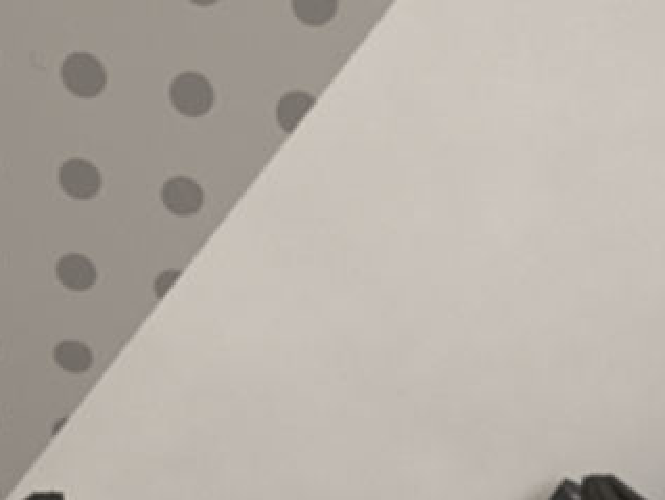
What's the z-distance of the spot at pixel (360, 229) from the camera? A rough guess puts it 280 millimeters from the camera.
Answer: Roughly 165 millimeters.
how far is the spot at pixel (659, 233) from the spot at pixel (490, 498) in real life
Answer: Roughly 74 millimeters.
